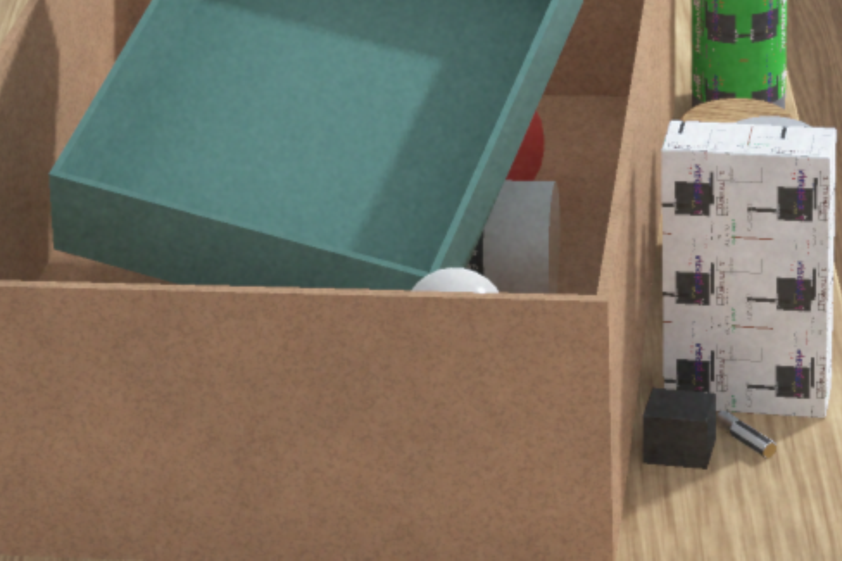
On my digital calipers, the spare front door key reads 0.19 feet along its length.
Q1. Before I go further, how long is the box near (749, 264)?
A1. 0.6 feet

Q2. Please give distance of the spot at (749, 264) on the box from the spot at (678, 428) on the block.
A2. 0.3 feet

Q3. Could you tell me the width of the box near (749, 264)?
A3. 0.3 feet

